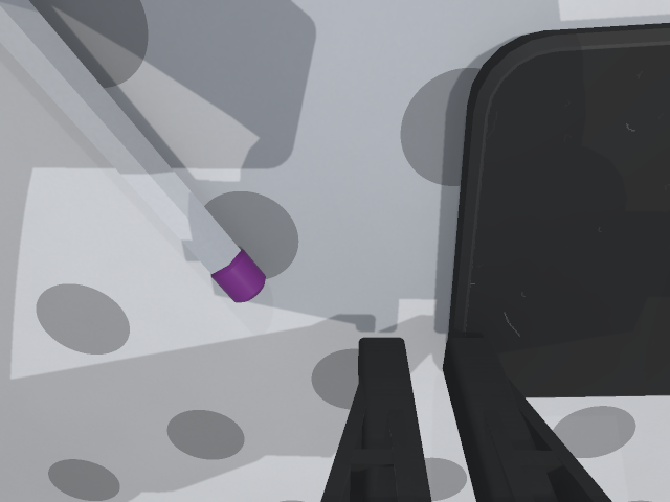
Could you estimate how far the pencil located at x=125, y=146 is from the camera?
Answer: 7.9 cm
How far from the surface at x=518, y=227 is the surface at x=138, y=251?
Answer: 7.5 cm
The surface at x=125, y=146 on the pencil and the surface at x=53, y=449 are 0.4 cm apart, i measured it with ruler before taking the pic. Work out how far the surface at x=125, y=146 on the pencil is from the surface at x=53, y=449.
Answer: Roughly 10.4 cm. The 0.4 cm figure must have the wrong number or unit.
